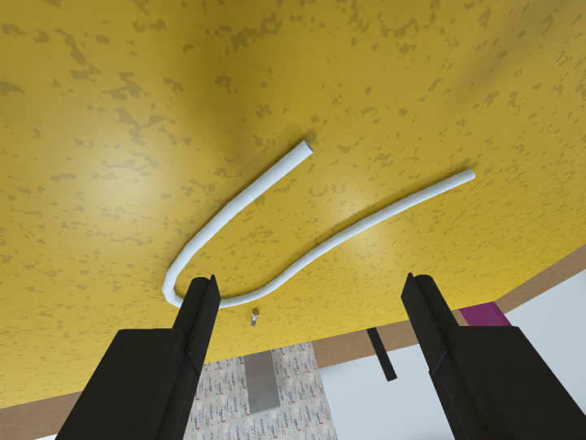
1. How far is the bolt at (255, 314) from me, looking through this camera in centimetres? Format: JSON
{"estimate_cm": 22.9}
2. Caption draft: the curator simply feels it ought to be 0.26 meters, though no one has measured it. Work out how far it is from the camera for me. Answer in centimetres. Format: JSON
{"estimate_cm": 22.9}
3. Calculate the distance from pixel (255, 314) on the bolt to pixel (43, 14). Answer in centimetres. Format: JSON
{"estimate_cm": 21.2}
